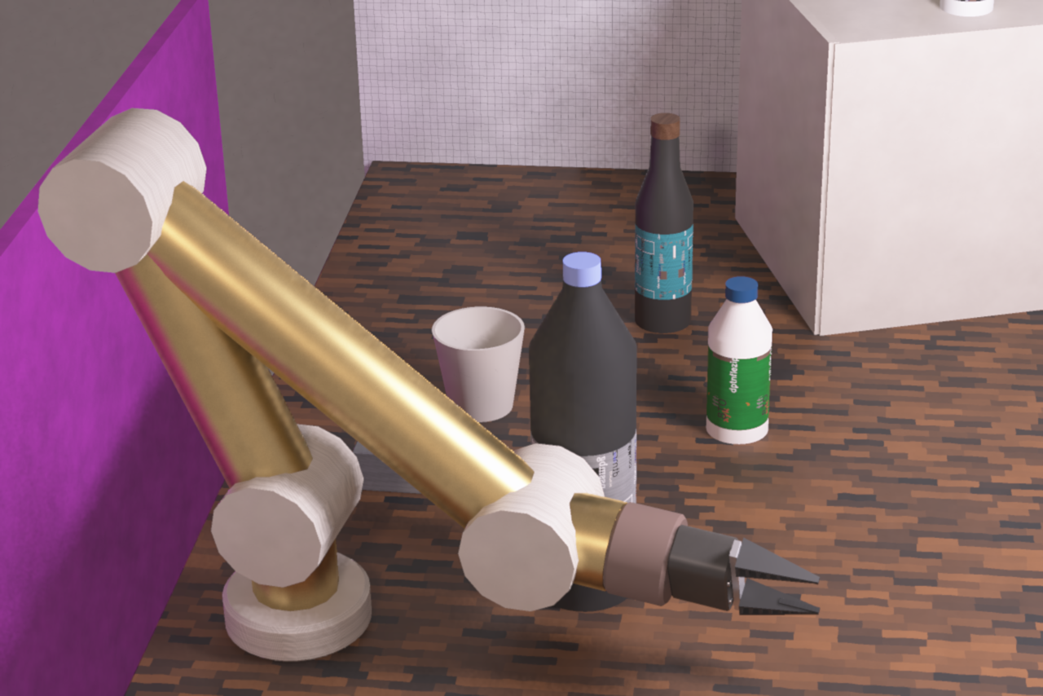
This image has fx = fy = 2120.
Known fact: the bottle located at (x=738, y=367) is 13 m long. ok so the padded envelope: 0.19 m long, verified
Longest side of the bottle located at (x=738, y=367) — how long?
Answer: 13 m can't be right. It looks like about 0.16 m.
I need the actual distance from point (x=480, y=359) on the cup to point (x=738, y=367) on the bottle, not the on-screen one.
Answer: Around 0.25 m.
